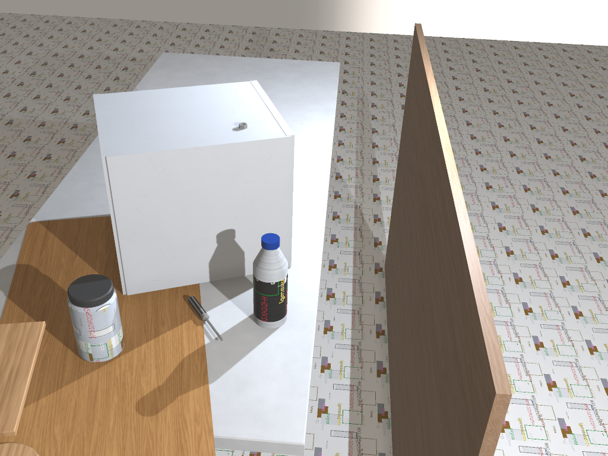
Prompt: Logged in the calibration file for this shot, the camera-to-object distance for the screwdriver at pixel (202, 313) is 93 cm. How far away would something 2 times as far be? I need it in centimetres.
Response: 186 cm

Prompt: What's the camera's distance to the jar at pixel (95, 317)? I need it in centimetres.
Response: 81.3 cm

